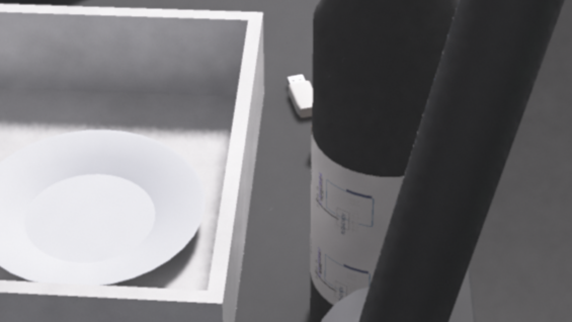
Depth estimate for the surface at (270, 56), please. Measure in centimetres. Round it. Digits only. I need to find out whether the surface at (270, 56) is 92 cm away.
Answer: 122
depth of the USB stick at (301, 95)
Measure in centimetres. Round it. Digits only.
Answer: 116
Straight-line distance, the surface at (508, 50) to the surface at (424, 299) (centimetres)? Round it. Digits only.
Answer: 15
